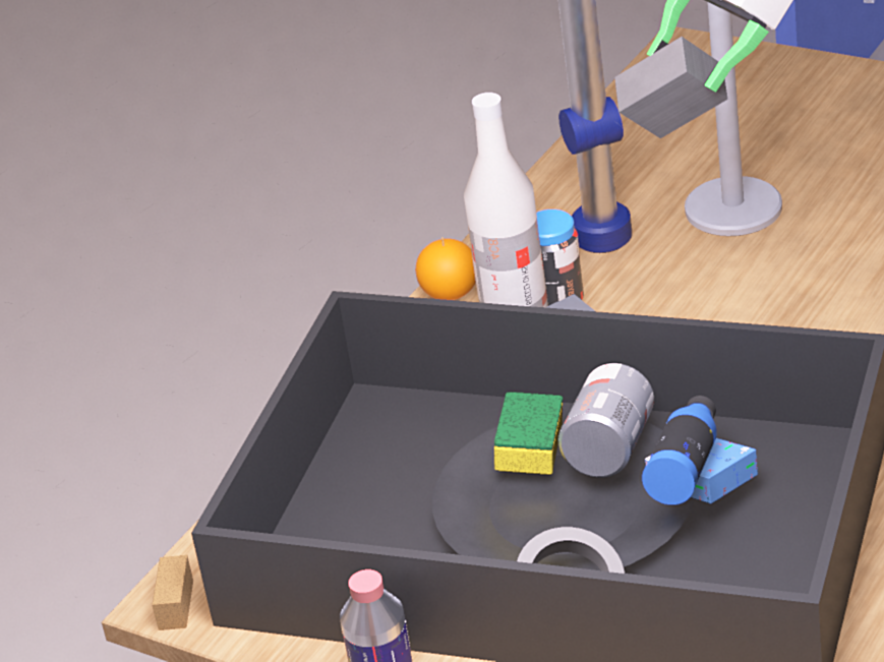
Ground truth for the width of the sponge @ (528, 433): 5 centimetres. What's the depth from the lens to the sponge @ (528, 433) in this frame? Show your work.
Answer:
Actual span ~ 5.0 cm (given)
Edge pixels: (496, 430), (559, 435)
Span in pixels = sqrt((559 - 496)**2 + (435 - 430)**2) = 63 px
Focal length ~ 2370 px
Distance = focal length * actual span / span in pixels = 2370 * 5.0 / 63 = 188.1 cm
